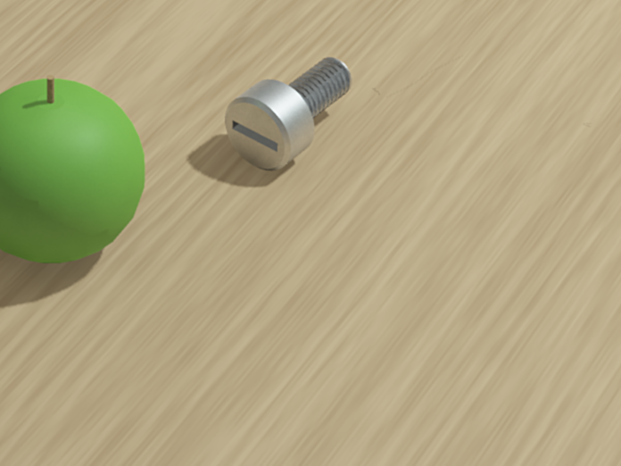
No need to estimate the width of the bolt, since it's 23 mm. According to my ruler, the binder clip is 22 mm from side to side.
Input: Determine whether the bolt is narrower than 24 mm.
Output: Yep
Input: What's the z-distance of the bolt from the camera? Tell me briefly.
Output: Depth: 669 mm.
